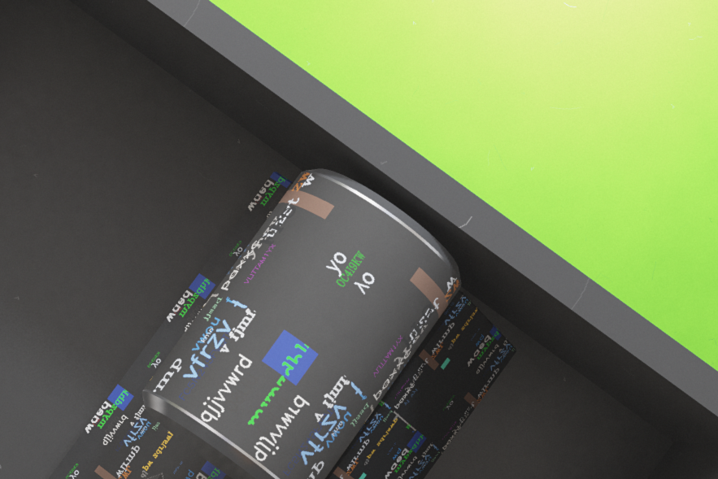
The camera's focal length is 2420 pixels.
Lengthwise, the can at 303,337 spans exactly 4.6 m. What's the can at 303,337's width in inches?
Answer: 2.9 inches
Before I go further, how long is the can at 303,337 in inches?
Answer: I think there's been a mix-up: it looks like 4.6 inches, not 4.6 m.
